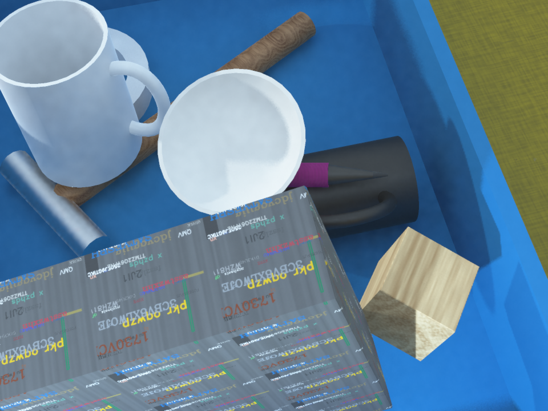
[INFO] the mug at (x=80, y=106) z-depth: 64.3 cm
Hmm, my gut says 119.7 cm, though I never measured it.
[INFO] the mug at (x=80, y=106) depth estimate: 64.3 cm
